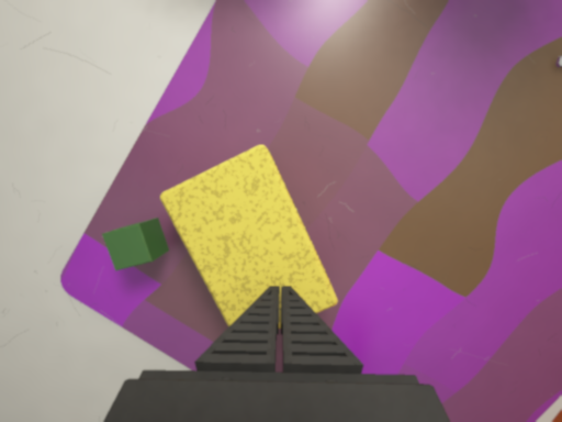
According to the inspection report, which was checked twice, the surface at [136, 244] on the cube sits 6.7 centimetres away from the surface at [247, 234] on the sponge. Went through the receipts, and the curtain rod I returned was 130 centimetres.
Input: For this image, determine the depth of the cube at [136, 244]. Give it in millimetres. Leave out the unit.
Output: 148
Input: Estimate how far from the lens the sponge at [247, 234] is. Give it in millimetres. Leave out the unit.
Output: 137
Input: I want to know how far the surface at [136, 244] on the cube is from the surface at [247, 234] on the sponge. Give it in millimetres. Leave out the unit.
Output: 67
